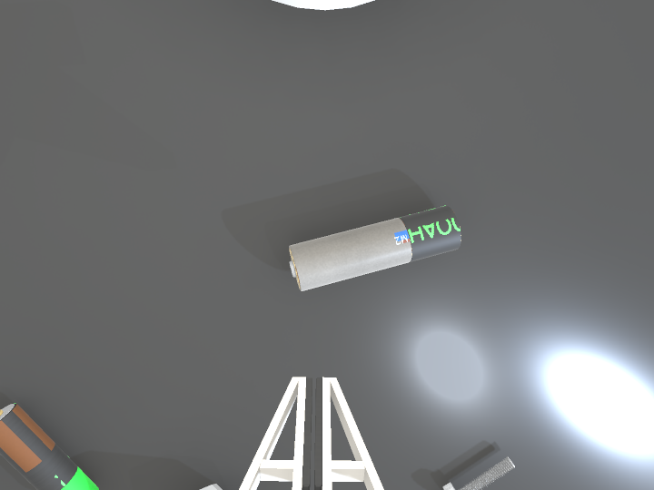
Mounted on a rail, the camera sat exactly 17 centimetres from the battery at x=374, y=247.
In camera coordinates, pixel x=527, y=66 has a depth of 18.2 centimetres.
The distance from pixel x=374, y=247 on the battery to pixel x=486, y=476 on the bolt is 13.5 centimetres.
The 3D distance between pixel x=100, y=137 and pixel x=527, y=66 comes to 16.4 centimetres.
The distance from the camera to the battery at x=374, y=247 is 17 centimetres.
